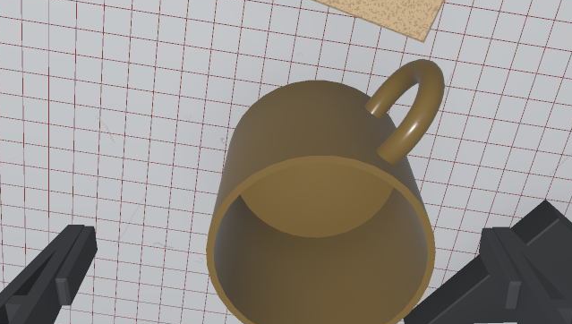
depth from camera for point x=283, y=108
11.4 in
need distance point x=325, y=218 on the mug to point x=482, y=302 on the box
3.7 in
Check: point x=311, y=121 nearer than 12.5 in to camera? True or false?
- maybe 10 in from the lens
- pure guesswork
True
